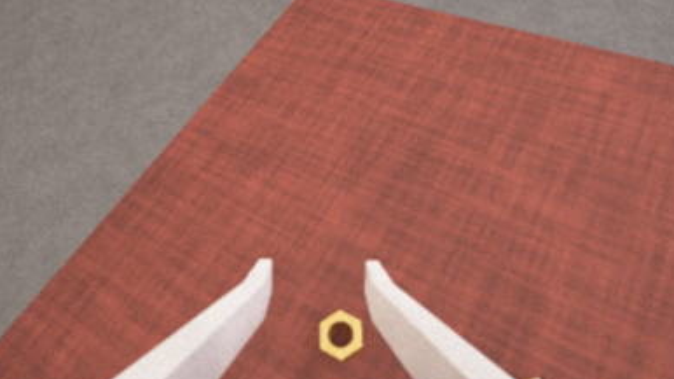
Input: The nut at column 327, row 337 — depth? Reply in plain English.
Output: Close to 22 centimeters.
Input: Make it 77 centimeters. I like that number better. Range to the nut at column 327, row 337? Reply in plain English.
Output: Looks like 22 centimeters.
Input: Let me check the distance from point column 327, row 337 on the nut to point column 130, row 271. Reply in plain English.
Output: Around 12 centimeters.
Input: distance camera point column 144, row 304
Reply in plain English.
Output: Depth: 26 centimeters.
